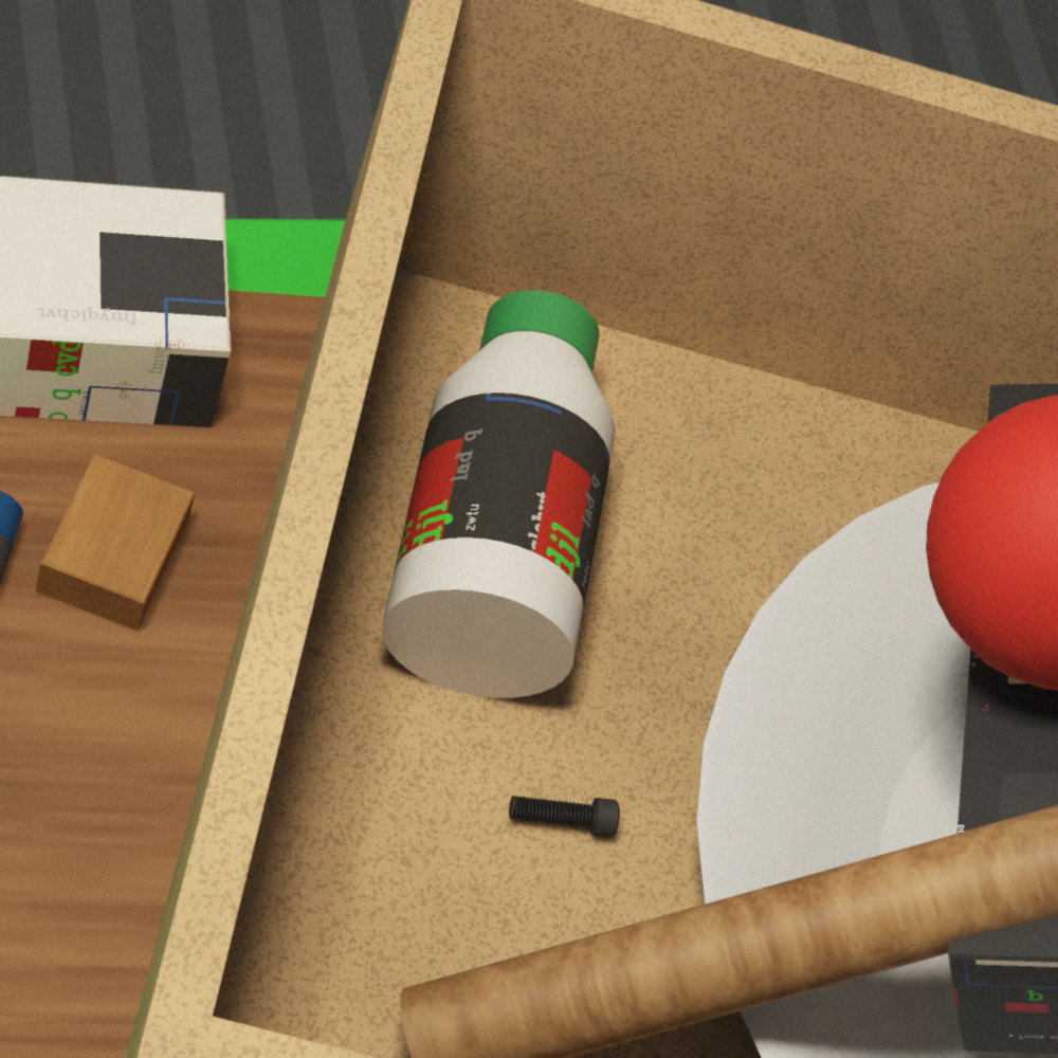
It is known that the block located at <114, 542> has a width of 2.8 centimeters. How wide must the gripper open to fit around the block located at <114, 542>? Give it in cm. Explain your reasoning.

Physical size ≈ 2.8 cm, as given
Answer: 2.8 cm
